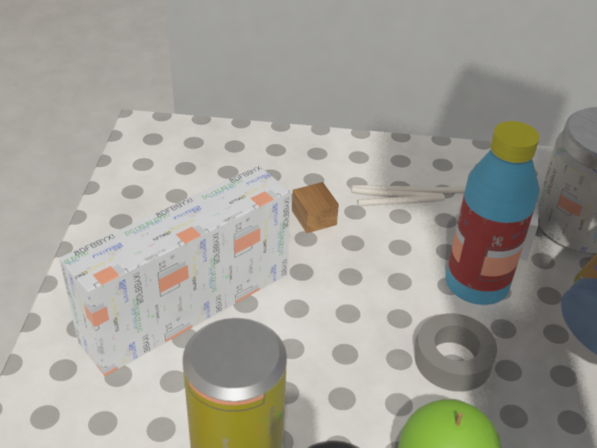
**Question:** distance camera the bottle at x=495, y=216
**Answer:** Approximately 0.565 m.

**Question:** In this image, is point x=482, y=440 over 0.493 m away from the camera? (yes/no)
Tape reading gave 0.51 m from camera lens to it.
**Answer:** yes

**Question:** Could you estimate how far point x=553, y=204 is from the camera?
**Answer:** Depth: 0.712 m.

